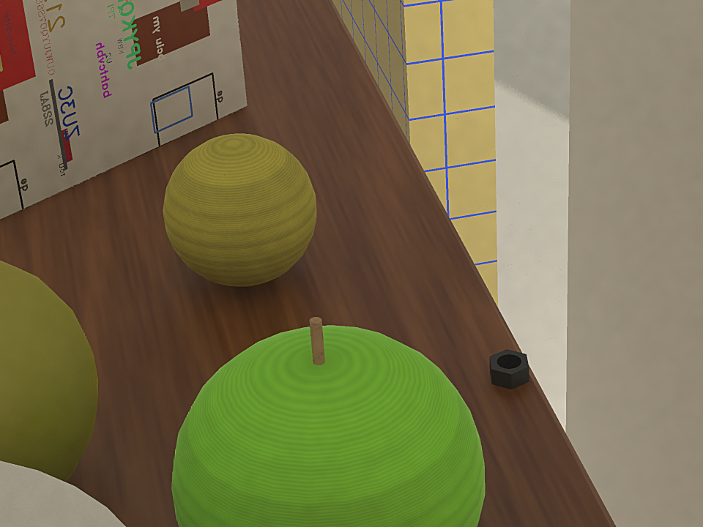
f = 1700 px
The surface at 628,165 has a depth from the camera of 114.1 cm.
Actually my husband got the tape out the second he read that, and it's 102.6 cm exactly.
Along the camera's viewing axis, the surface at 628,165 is 102.6 cm out.
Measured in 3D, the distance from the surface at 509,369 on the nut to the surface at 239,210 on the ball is 7.6 cm.
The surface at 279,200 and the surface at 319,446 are 12.5 cm apart.
